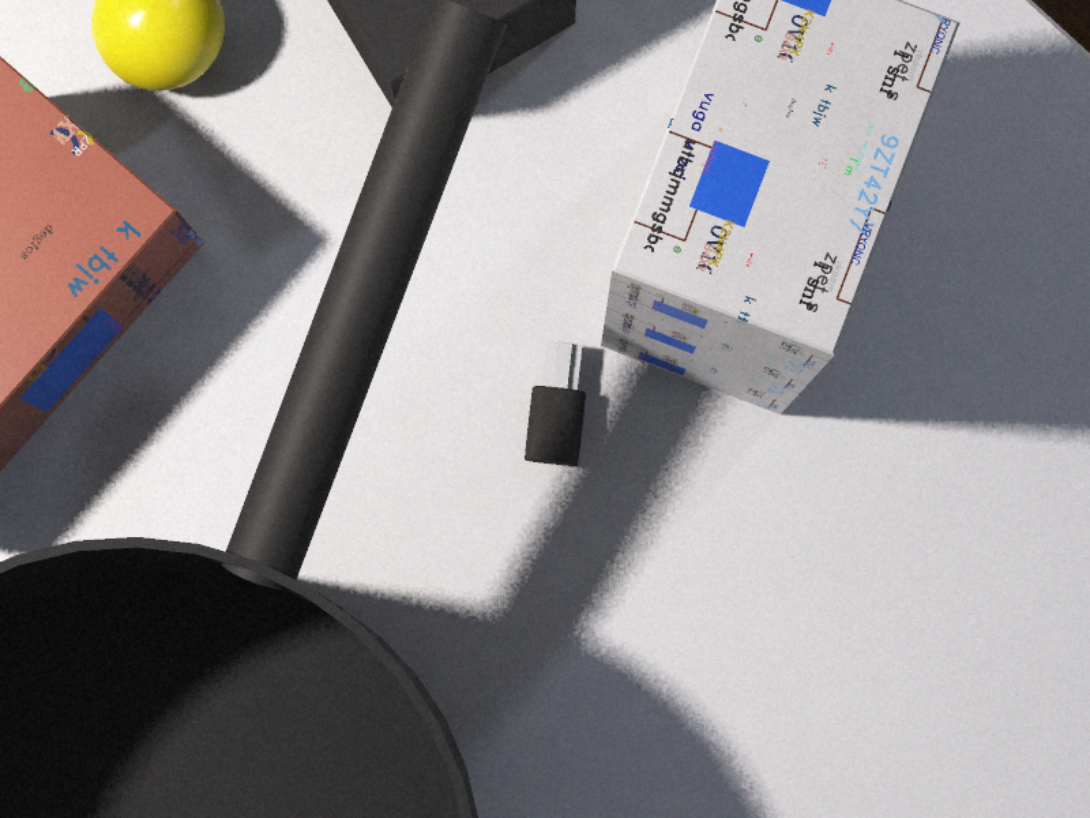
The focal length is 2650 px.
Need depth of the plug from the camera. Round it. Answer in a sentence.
Seen from the camera, the plug lies at a depth of 86 centimeters.

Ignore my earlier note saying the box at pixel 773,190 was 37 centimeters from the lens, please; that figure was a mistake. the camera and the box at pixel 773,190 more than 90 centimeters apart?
nope

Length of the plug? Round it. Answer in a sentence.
The span of the plug along its longest direction is 4 centimeters.

